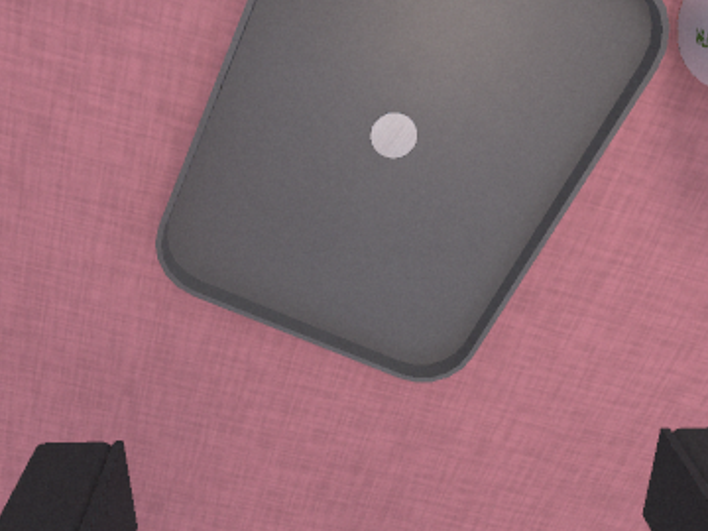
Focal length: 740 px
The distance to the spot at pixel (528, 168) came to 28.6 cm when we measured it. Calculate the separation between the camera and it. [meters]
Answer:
0.286m
